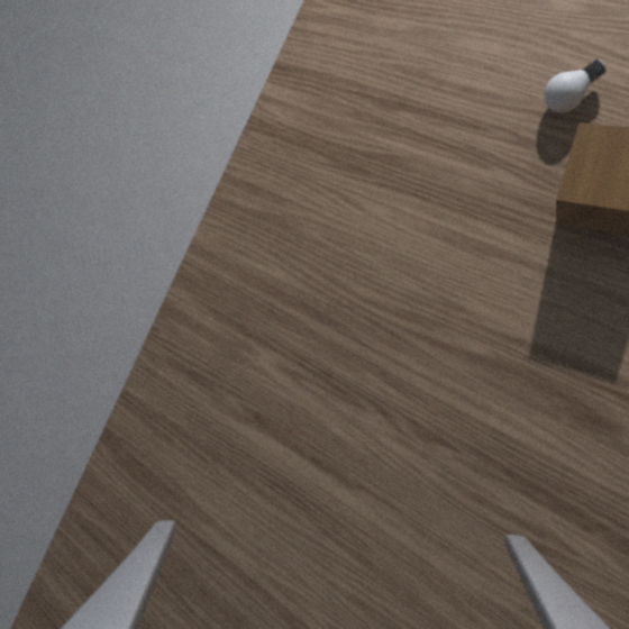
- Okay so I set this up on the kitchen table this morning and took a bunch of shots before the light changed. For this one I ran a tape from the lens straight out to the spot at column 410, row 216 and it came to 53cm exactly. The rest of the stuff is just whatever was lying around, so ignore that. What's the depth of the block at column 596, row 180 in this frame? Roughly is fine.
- About 41cm
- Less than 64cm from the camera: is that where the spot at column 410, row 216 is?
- Yes
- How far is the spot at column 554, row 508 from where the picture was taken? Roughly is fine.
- About 44cm
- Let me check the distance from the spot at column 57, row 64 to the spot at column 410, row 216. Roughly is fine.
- About 217cm
